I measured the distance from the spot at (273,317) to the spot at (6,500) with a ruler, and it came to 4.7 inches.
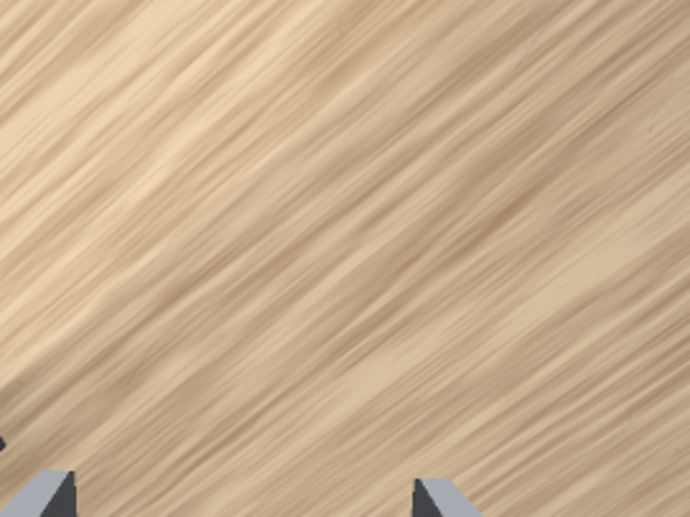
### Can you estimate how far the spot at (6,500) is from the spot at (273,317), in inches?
4.7

